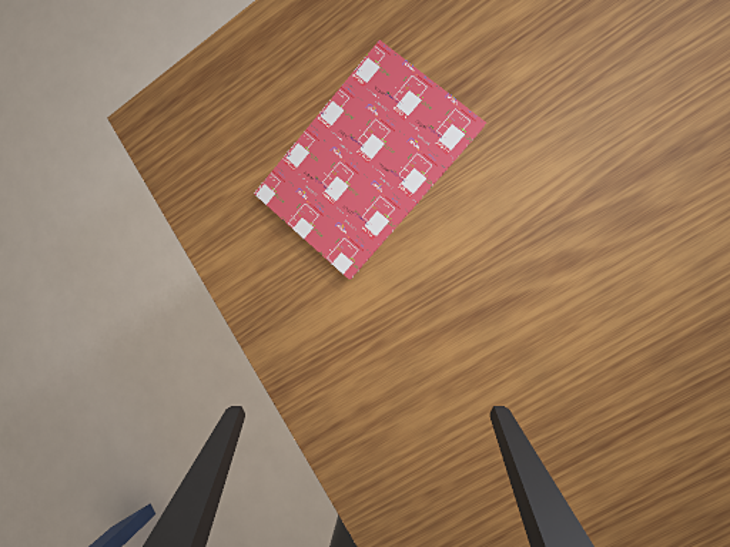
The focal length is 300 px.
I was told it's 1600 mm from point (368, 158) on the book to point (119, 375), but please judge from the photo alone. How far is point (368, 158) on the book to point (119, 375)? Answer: ~1366 mm
